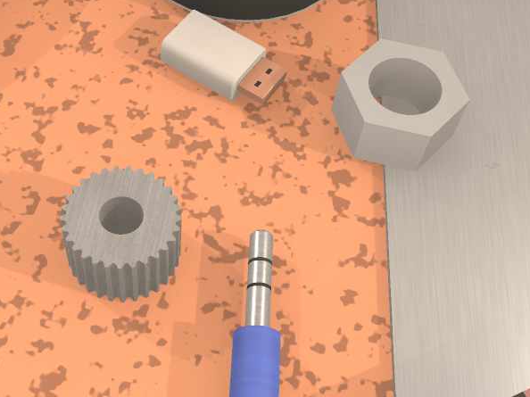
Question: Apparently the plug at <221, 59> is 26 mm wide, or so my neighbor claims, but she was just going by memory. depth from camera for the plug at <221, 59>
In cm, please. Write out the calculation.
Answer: Actual span ≈ 1.9 cm
Endpoints: (207, 87), (238, 34)
Span in pixels = √((238 − 207)² + (87 − 34)²) = 61 px
Focal length ≈ 850 px
Distance from the camera = focal length × actual span ÷ span in pixels = 850 × 1.9 ÷ 61 = 26.5 cm
